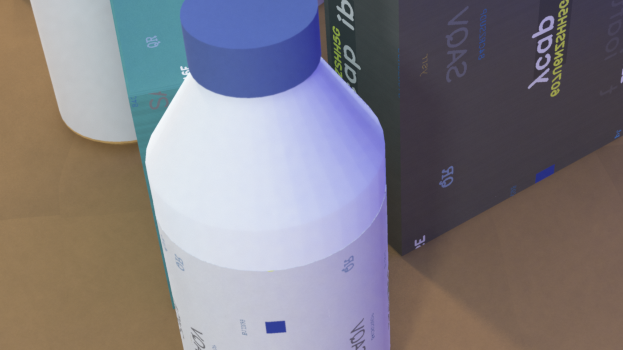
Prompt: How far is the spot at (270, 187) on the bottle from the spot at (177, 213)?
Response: 2.4 centimeters

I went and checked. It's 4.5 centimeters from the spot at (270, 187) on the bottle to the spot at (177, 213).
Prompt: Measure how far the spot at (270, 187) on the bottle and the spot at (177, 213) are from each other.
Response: 4.5 centimeters

